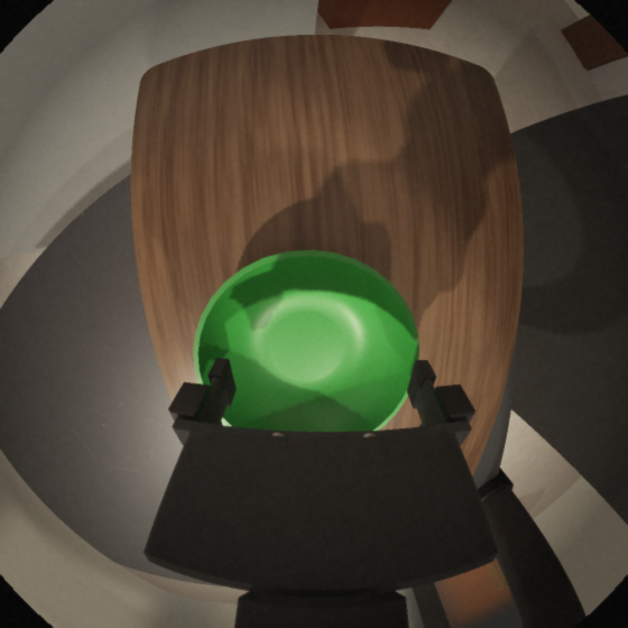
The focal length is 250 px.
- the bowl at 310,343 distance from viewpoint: 6.9 in
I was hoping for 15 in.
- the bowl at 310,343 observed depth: 6.9 in
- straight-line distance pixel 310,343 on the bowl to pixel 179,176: 5.9 in
